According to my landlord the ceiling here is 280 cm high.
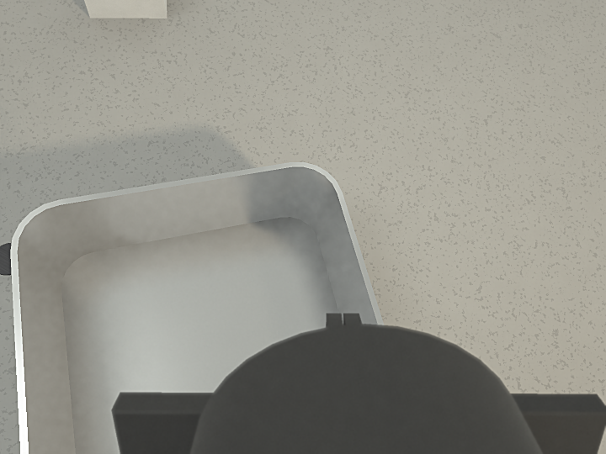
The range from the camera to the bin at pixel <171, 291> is 37 cm.
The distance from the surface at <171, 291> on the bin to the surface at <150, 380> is 6.3 cm.
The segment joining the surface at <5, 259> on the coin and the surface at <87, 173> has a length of 8.7 cm.
